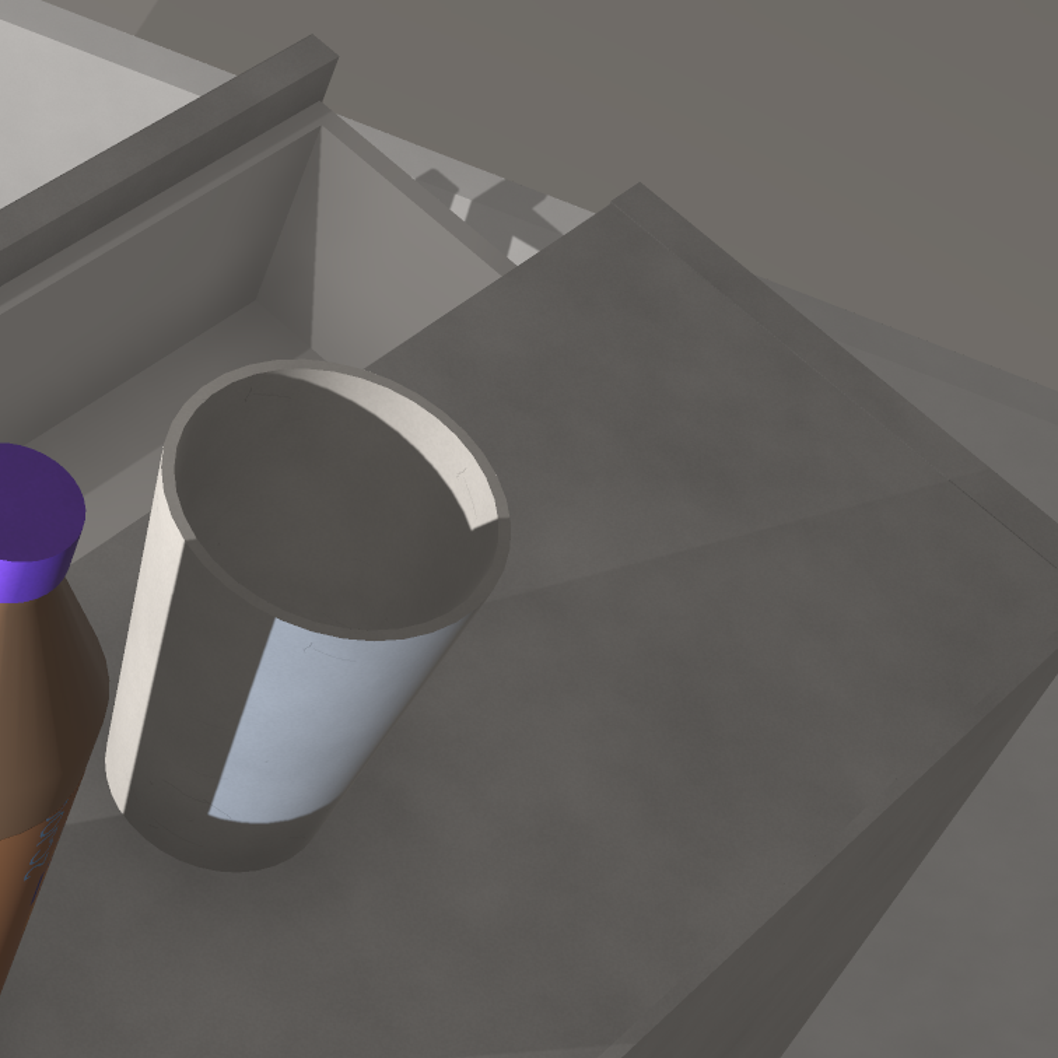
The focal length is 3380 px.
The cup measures 0.076 m across.
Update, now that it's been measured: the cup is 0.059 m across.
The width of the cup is 0.059 m.
